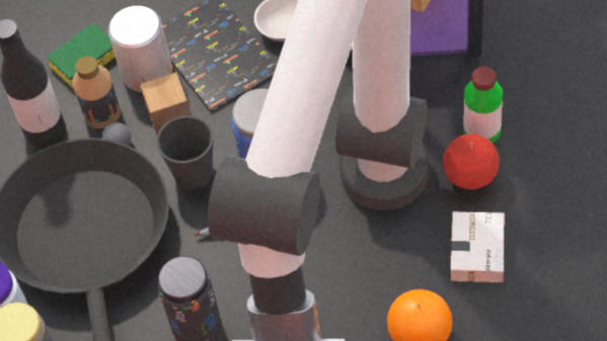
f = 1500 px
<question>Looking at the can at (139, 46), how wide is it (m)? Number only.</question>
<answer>0.07</answer>
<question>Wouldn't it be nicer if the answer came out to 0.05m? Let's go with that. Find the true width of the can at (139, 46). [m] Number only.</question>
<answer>0.07</answer>
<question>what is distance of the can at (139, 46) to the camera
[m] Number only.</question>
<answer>2.04</answer>
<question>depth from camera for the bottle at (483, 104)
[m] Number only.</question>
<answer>1.95</answer>
